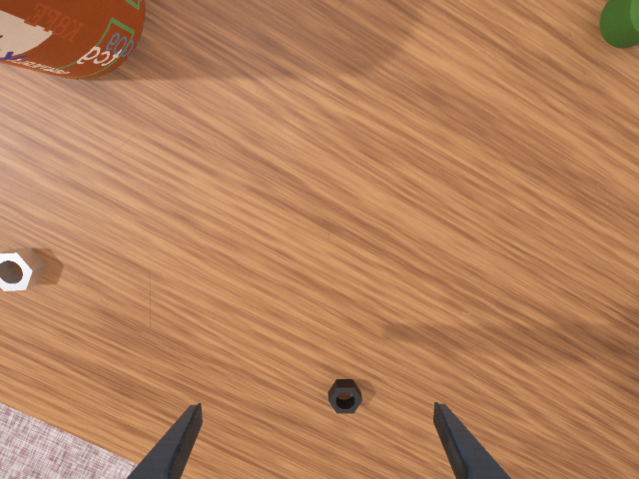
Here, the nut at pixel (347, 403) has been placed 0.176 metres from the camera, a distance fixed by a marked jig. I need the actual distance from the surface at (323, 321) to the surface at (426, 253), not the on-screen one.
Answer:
0.05 metres
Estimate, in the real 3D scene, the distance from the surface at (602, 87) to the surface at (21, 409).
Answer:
0.266 metres
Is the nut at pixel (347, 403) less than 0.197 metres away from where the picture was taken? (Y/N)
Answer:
Y
